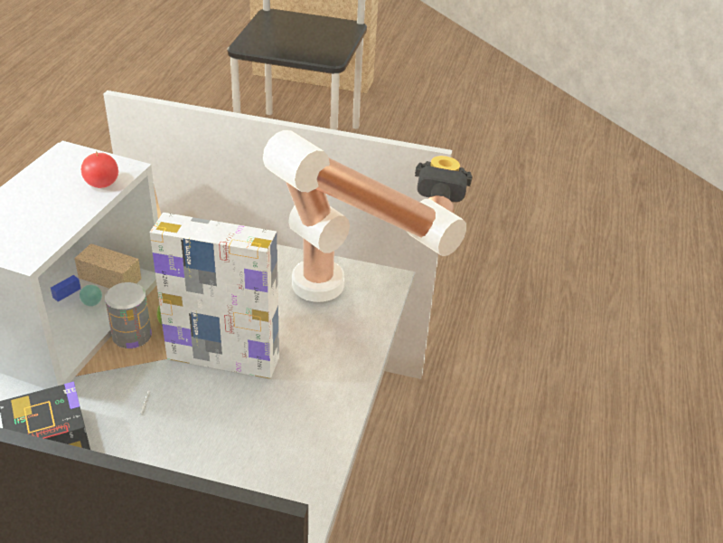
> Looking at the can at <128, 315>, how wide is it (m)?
0.07 m
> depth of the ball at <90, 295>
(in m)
1.67 m
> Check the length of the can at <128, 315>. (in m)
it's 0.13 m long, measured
0.13 m
